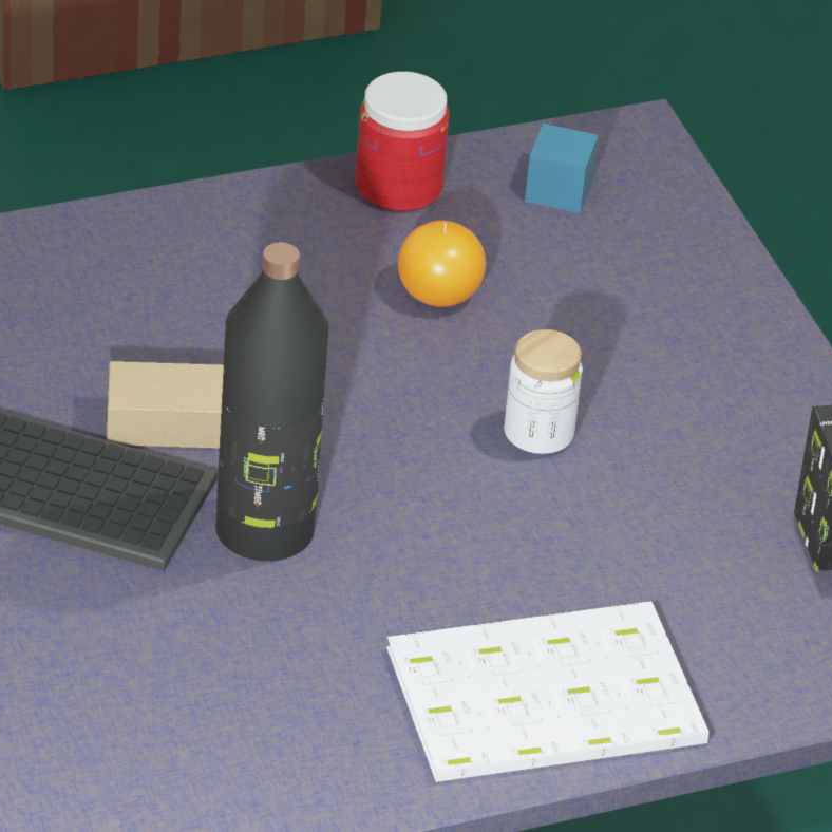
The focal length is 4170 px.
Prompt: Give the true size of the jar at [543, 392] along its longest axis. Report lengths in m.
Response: 0.11 metres

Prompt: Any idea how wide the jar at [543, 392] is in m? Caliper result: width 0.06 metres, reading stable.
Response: 0.06 metres

